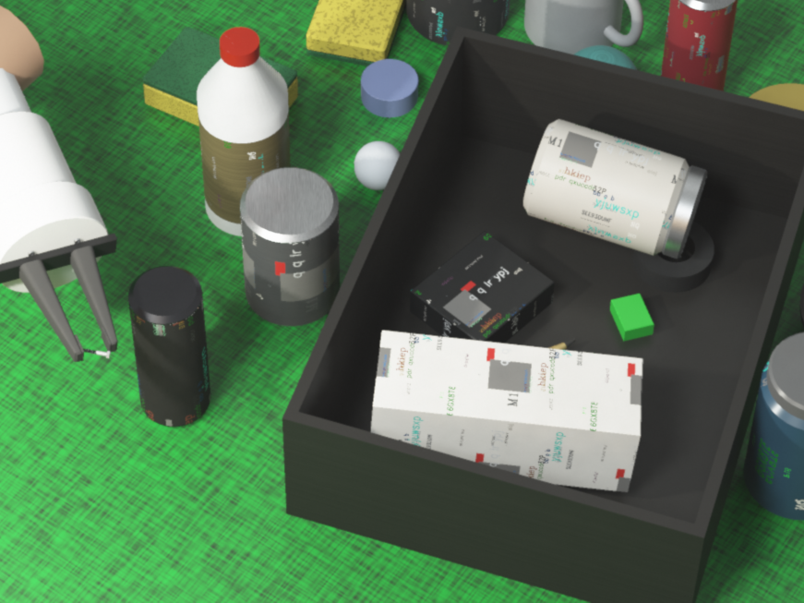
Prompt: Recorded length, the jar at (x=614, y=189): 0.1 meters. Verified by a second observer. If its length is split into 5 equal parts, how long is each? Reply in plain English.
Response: That comes to 0.02 meters.

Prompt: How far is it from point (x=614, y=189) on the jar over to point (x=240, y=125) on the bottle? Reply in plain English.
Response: From point (x=614, y=189) on the jar to point (x=240, y=125) on the bottle it is 0.23 meters.

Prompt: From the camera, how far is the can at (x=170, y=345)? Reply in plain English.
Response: Along the camera's viewing axis, the can at (x=170, y=345) is 1.41 meters out.

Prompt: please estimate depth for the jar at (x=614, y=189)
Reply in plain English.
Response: The range from the camera to the jar at (x=614, y=189) is 1.5 meters.

